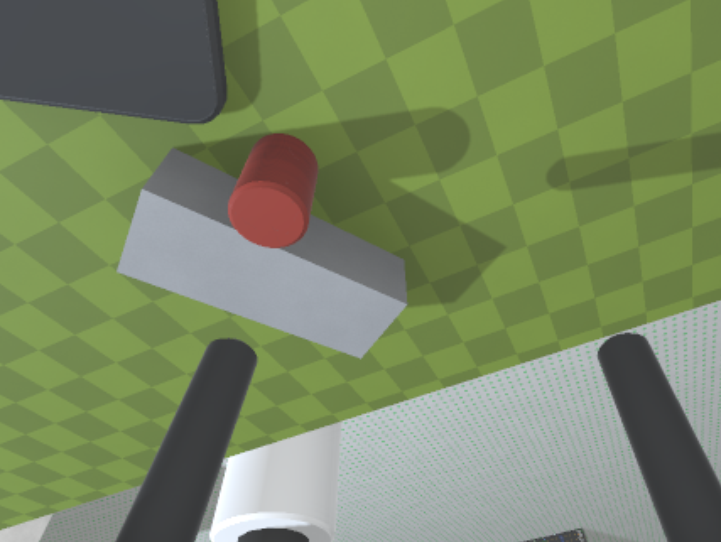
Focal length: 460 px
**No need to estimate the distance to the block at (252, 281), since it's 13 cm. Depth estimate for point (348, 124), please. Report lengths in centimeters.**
approximately 12.4 cm

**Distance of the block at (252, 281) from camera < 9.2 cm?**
no

